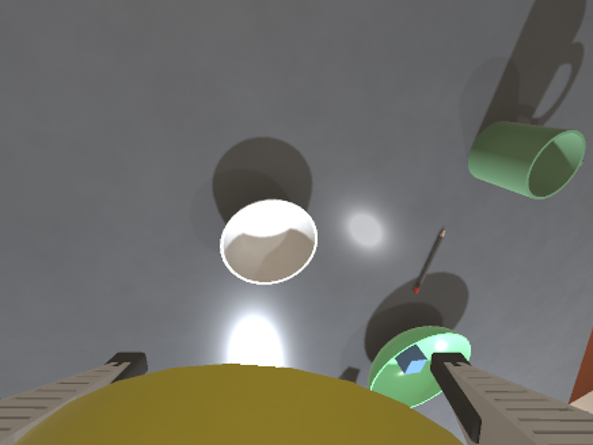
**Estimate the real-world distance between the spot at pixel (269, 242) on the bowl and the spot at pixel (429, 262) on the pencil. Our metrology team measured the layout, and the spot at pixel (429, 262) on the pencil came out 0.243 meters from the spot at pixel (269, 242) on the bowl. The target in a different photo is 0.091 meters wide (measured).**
0.243 meters

